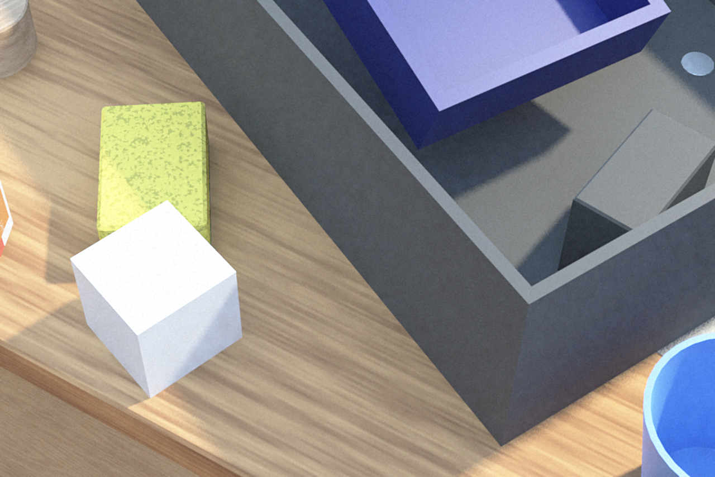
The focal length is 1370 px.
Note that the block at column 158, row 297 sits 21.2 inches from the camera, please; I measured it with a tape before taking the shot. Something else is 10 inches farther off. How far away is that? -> Going by the figure you gave, it's 31.2 inches.
